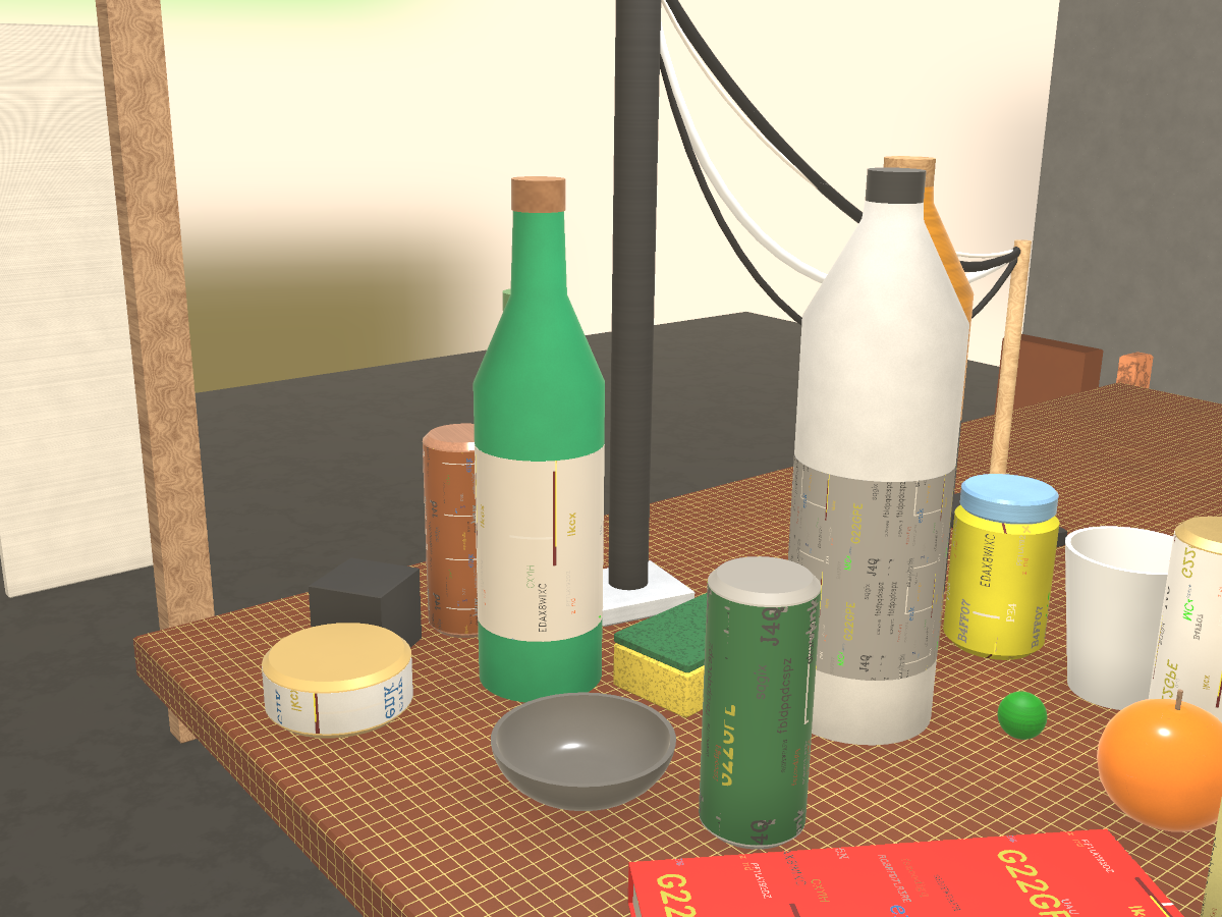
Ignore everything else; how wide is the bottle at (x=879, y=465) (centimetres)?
8.6 centimeters
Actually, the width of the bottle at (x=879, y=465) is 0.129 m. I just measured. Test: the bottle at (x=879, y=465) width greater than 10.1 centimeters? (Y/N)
Y
